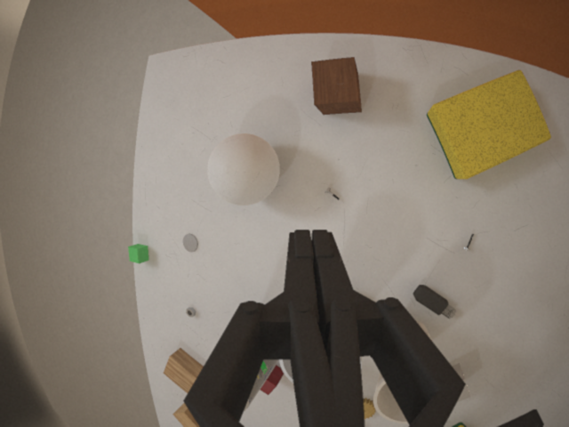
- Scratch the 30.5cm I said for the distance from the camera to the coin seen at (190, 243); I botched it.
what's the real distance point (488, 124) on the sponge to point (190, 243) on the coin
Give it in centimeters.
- It comes to 36.9cm.
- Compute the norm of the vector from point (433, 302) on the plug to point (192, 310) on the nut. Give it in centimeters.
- The distance is about 31.3cm.
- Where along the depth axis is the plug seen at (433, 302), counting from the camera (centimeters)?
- 25.7cm or so.
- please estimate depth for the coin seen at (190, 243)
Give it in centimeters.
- It's about 35.9cm away.
